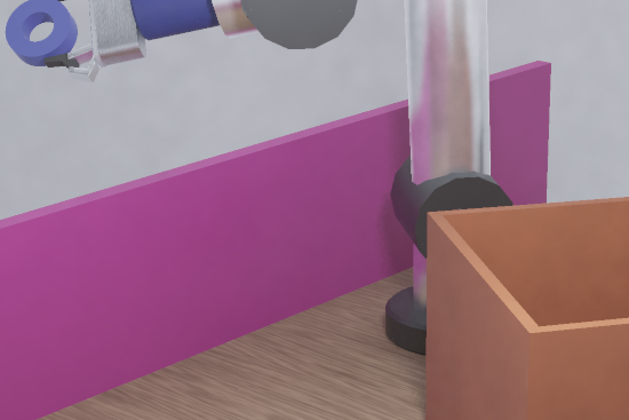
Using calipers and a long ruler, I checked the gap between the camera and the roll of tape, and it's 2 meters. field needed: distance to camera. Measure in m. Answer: 2 meters.
